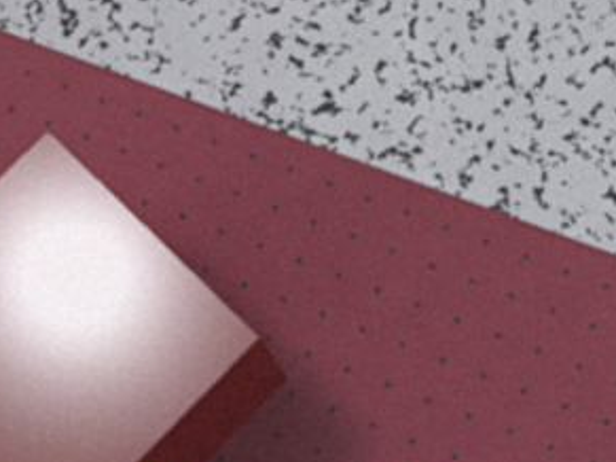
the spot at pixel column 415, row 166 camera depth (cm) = 109.7
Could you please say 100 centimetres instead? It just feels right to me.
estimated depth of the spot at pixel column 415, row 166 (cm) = 109.7
